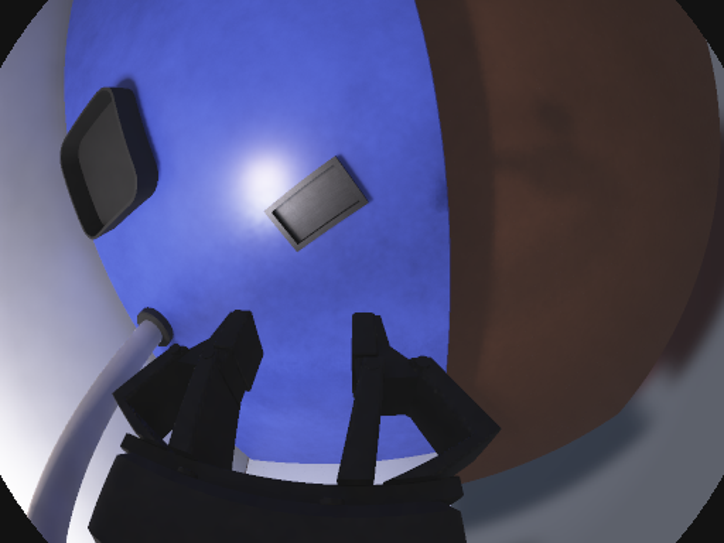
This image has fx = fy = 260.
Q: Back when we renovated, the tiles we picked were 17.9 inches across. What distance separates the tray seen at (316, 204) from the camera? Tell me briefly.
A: Roughly 12.3 inches.
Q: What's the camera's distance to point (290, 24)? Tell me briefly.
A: 8 inches, roughly.
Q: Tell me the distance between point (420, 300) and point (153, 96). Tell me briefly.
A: Estimated: 20.4 inches.
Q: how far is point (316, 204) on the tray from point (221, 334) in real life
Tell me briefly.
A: They're about 10 inches apart.
